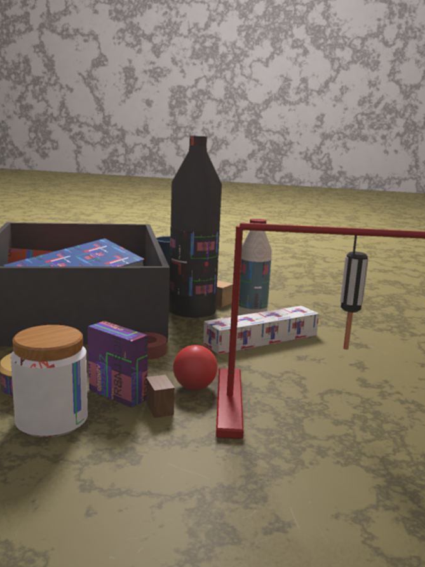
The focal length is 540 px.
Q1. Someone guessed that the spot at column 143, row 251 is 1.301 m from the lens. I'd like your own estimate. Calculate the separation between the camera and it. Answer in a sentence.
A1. The depth of the spot at column 143, row 251 is 1.195 m.

